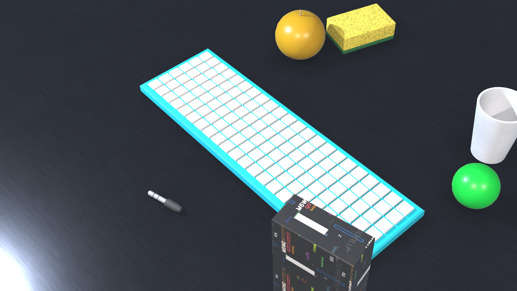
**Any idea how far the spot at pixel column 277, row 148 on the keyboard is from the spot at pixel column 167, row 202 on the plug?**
16.5 cm

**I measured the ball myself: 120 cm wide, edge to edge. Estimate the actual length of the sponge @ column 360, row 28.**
10.2 cm

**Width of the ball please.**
It looks closer to 5.5 cm, so I'd double-check that 120 cm.

